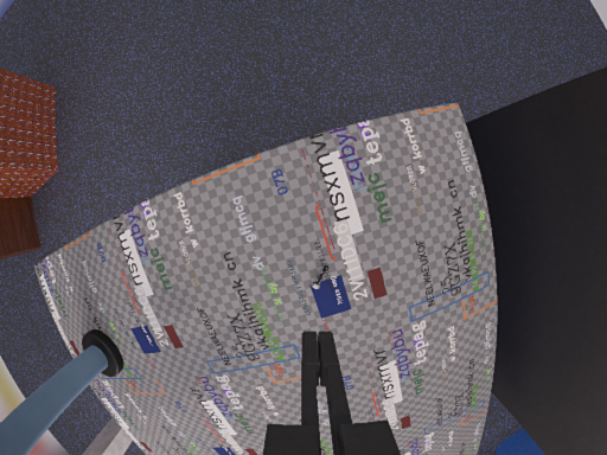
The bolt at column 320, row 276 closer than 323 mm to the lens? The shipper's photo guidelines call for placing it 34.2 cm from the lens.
yes
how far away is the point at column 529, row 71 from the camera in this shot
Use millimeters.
857
